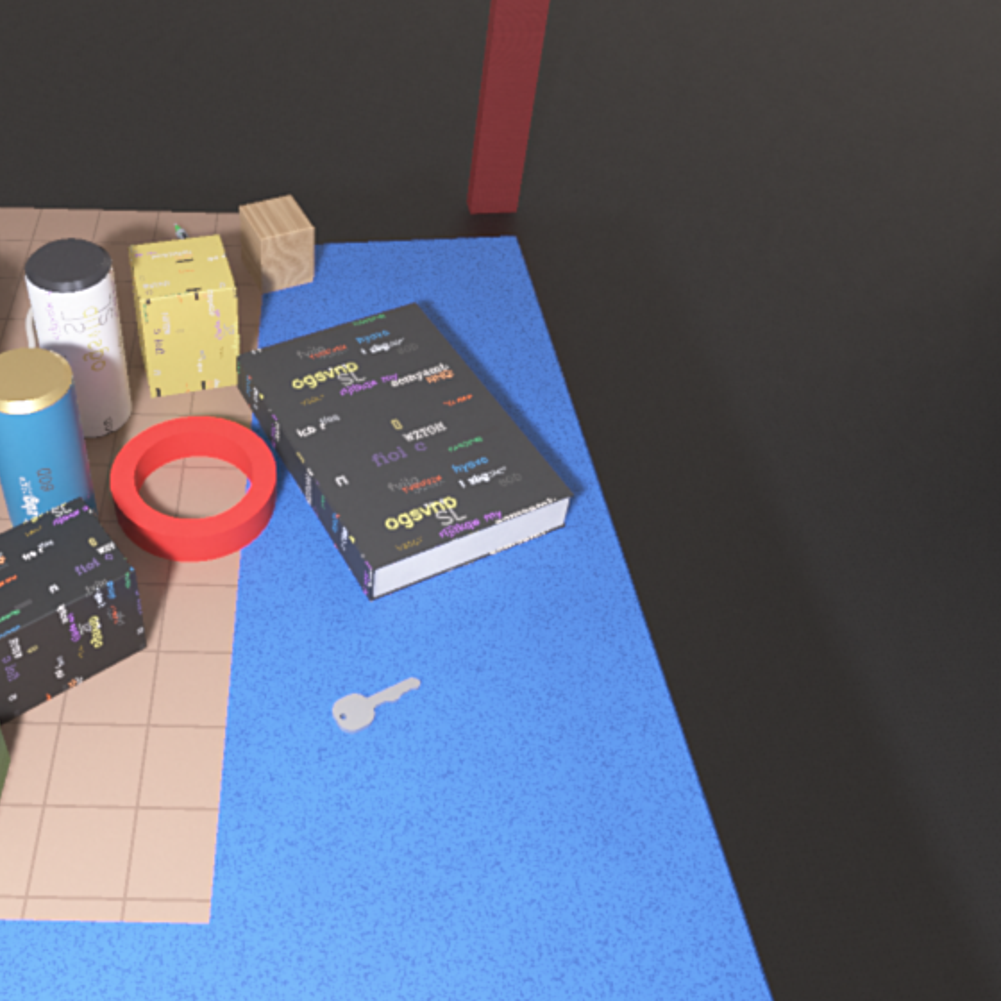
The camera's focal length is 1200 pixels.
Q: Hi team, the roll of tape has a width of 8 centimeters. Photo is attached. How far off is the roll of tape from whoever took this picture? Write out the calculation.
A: Physical size ≈ 8.0 cm (your figure)
Edge pixels: (111, 489), (274, 489)
Apparent size = 274 - 111 = 163 px
Distance from the camera = focal length * physical size / apparent size = 1200 * 8.0 / 163 = 58.9 cm
